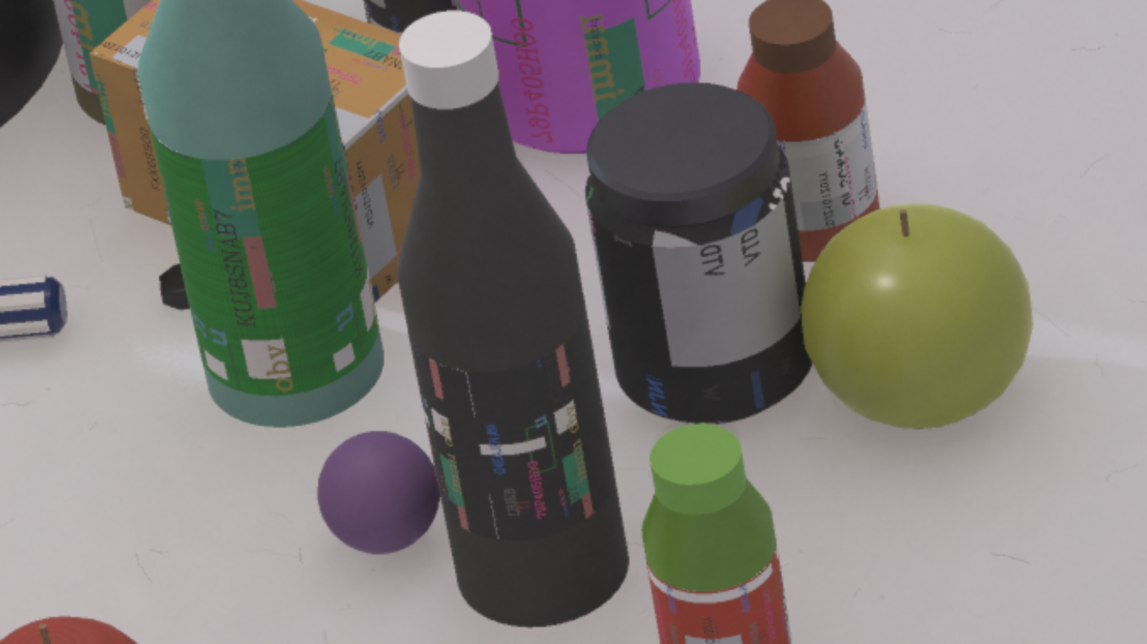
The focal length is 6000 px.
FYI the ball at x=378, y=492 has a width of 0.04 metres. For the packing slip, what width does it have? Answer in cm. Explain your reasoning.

Physical size = 4.0 cm (from the question)
There's nothing to calculate: the width is 4.0 cm.
